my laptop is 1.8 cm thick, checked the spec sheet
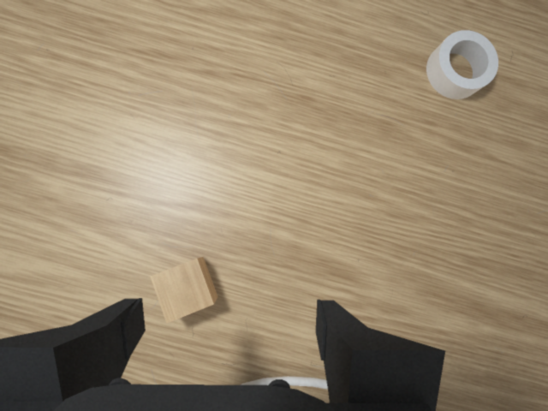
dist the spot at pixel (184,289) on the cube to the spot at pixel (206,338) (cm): 5.1
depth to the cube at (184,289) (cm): 22
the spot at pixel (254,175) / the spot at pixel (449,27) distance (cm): 20.9
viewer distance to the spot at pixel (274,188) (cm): 26.4
